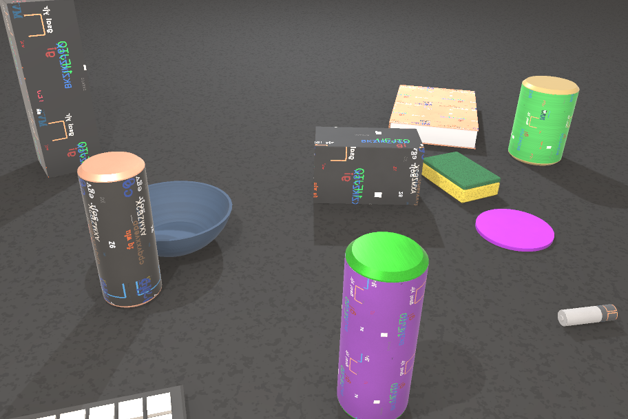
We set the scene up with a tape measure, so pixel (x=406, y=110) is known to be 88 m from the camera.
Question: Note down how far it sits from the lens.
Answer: It looks closer to 88.5 cm, so I'd double-check that 88 m.

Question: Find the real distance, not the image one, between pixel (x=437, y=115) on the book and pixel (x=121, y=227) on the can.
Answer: 56.6 cm

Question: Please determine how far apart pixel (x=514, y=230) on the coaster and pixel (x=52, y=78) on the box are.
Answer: 57.5 cm

